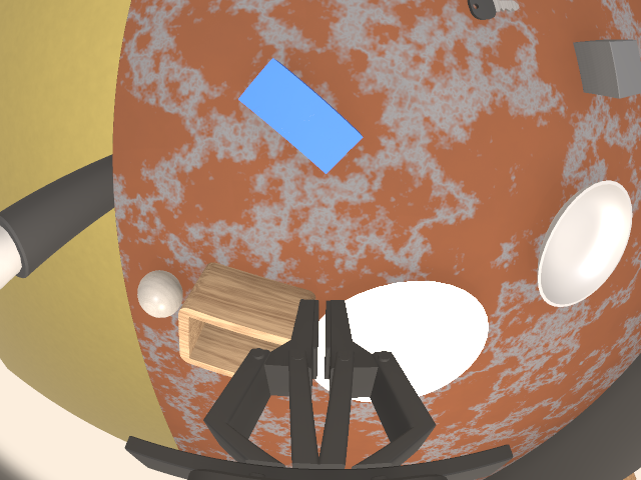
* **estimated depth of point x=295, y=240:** 8.2 inches
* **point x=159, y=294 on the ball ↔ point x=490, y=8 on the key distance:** 12.1 inches
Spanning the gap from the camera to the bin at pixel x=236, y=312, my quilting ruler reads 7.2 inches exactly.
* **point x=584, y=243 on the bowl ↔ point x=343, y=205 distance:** 9.1 inches
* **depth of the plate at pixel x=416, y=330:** 9.5 inches
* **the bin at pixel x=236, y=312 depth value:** 7.2 inches
